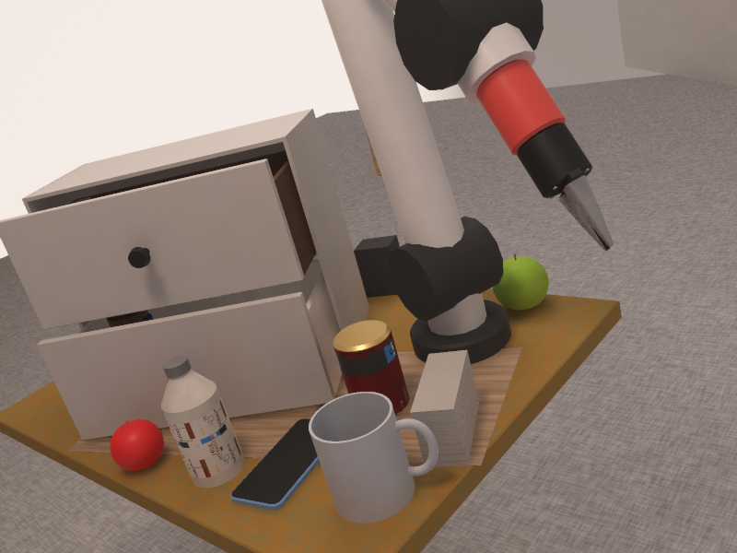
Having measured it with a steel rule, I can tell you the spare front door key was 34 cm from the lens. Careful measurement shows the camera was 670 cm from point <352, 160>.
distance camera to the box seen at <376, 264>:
167.1 cm
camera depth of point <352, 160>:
670 cm
